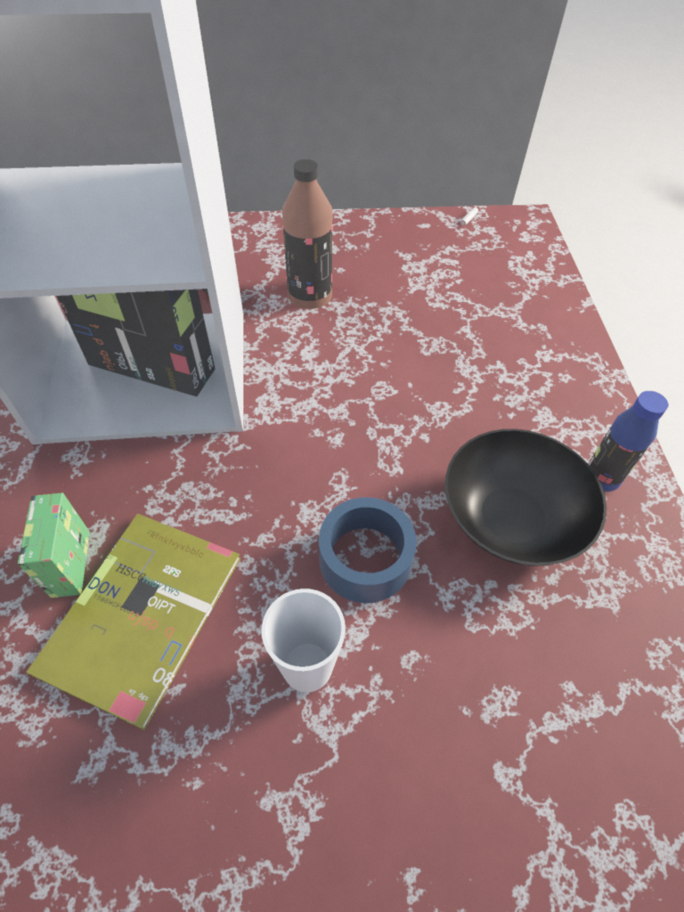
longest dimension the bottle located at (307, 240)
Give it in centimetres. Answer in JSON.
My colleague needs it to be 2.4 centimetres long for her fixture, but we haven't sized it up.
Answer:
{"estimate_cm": 20.3}
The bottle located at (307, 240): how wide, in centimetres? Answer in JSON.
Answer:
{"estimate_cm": 6.4}
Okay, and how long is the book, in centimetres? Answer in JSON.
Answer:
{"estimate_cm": 18.7}
